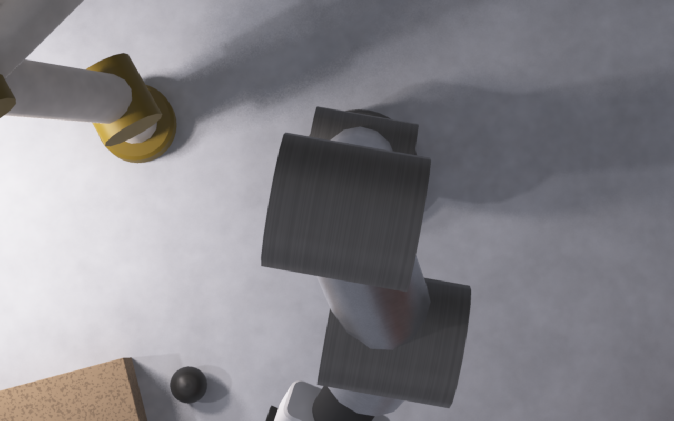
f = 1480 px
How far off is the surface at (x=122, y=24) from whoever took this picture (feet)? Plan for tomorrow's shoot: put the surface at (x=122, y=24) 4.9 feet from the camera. 5.8 feet.
